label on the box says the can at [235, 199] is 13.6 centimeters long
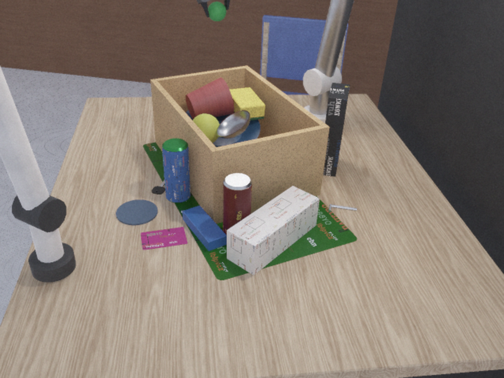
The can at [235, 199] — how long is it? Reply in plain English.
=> Along its longest axis, the can at [235, 199] measures 13.6 centimeters.
